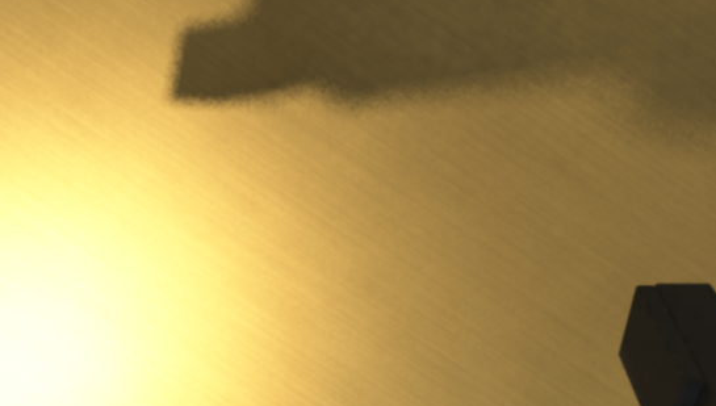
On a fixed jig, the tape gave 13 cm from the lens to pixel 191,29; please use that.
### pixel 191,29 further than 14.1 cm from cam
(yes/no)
No

